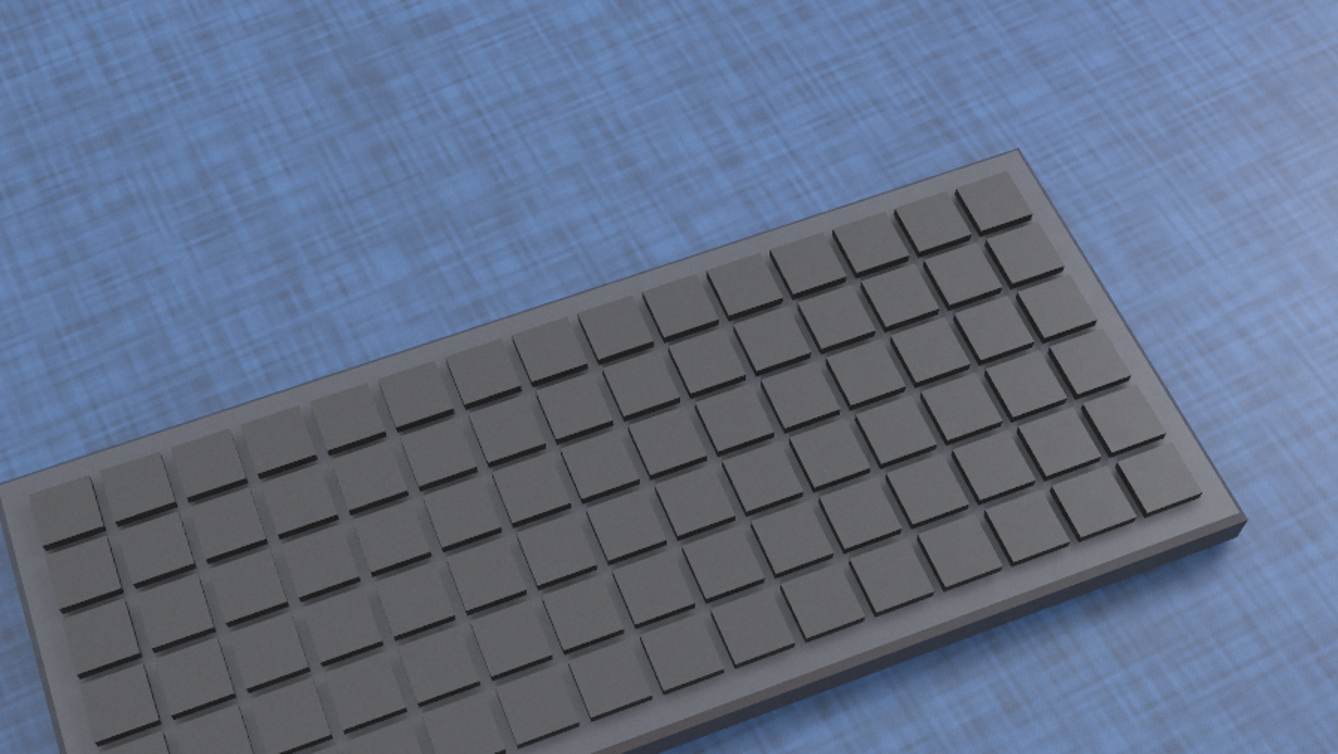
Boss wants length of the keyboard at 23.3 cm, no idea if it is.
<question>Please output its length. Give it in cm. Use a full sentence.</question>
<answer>The span of the keyboard along its longest direction is 29.9 cm.</answer>
